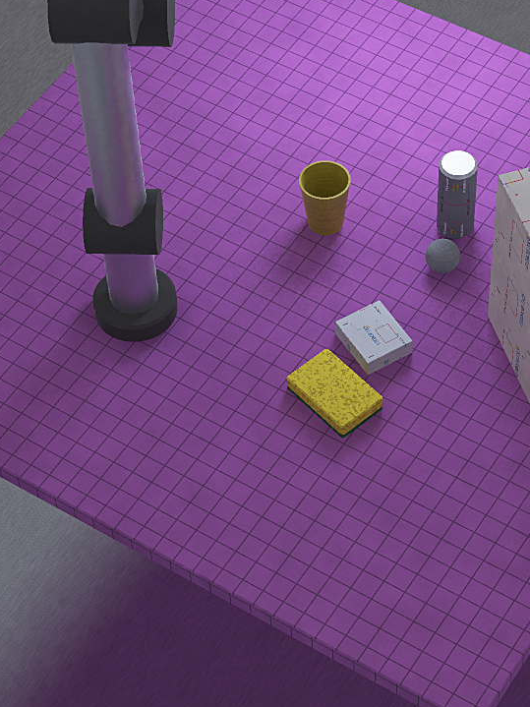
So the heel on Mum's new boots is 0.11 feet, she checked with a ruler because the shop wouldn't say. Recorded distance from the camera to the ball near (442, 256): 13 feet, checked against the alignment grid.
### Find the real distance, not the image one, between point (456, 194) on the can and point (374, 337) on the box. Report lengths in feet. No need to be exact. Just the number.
1

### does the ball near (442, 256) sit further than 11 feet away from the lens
Yep.

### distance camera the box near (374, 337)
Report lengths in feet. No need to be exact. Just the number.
13

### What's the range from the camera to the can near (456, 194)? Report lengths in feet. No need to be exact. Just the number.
13

